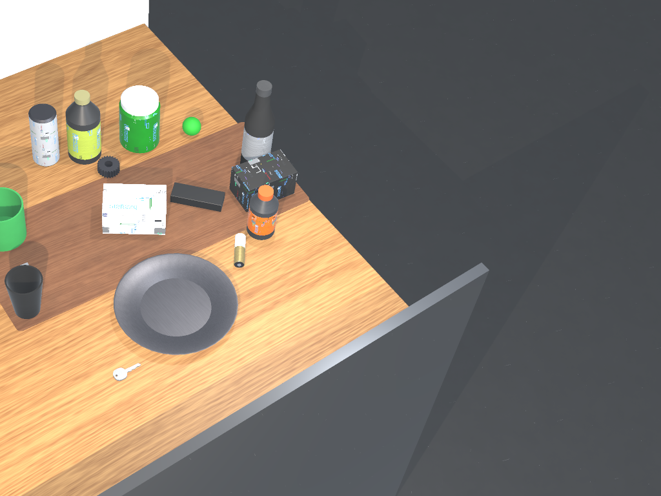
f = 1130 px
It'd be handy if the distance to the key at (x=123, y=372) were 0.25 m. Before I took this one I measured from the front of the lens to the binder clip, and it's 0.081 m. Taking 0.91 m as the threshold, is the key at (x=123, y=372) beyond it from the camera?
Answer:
Yes
